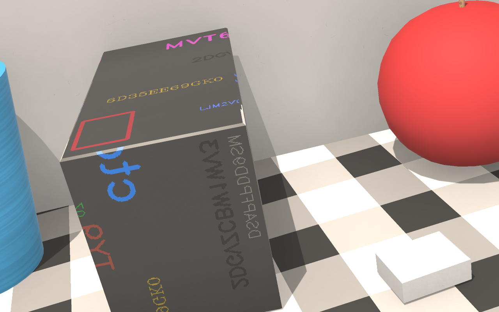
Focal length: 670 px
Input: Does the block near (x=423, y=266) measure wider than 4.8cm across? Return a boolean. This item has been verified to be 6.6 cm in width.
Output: True
